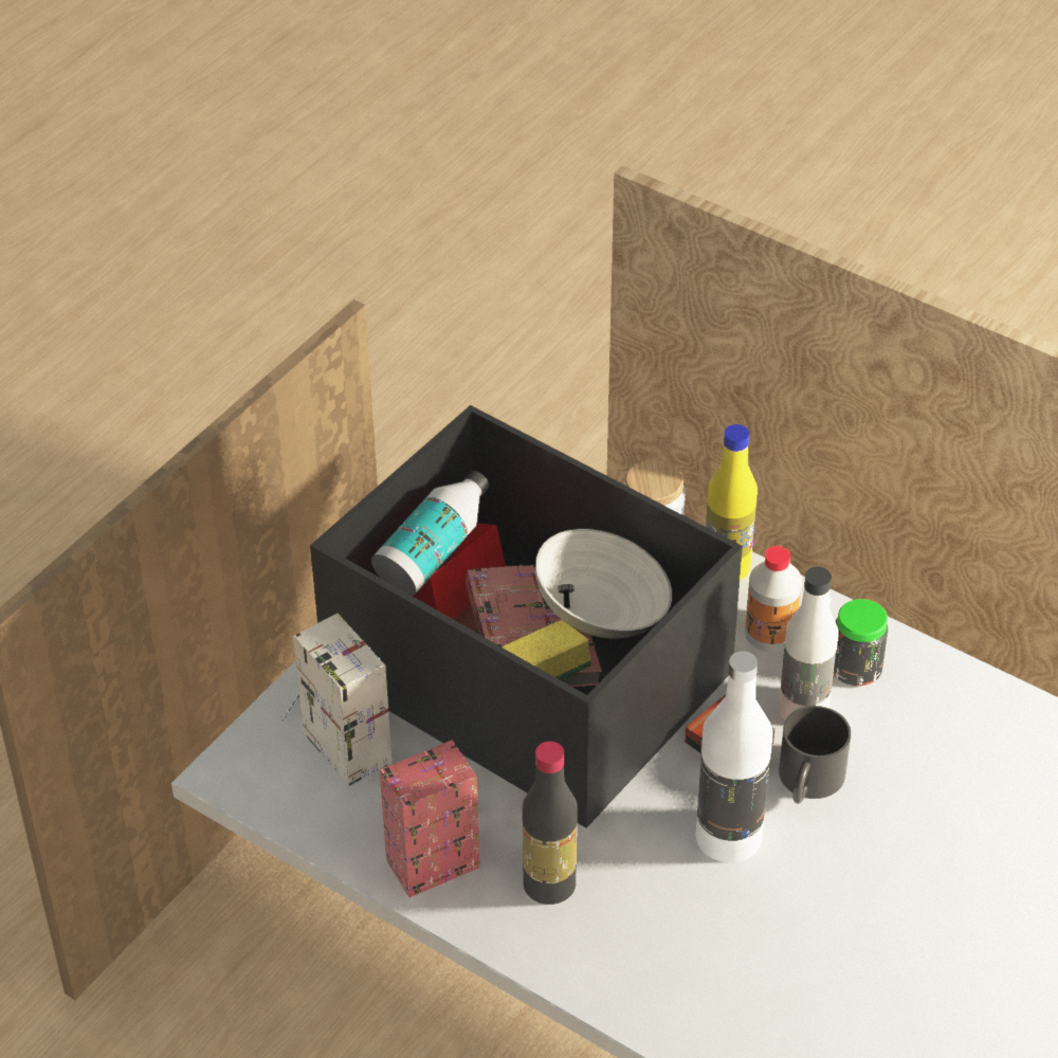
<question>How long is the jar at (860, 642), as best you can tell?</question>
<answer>About 0.11 metres.</answer>
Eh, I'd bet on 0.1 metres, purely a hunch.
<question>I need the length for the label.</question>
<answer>About 0.11 metres.</answer>
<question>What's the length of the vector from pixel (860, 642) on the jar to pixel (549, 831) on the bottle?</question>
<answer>About 0.49 metres.</answer>
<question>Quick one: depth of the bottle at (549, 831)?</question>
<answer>About 2.72 metres.</answer>
